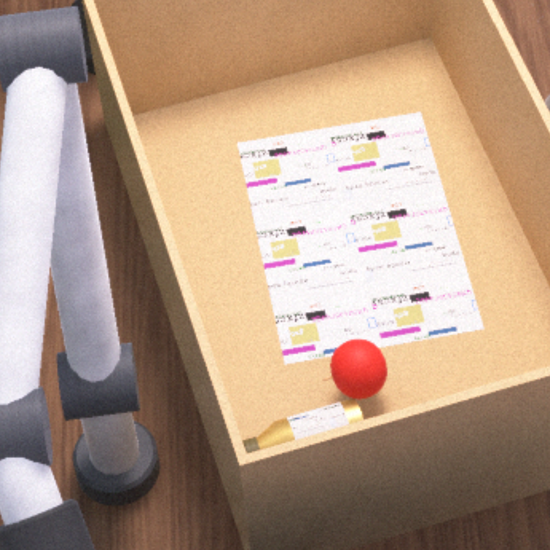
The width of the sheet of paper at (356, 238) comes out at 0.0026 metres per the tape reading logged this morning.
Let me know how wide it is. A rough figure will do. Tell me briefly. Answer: 0.0026 metres can't be right. It looks like about 0.2 metres.
